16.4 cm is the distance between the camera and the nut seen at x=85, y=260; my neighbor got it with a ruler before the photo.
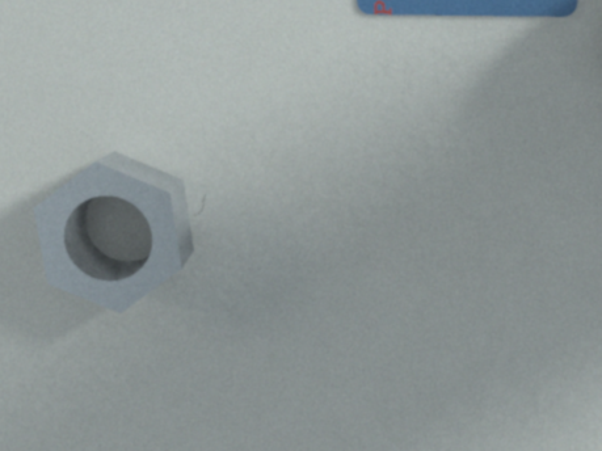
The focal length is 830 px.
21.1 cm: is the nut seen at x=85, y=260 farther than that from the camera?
No
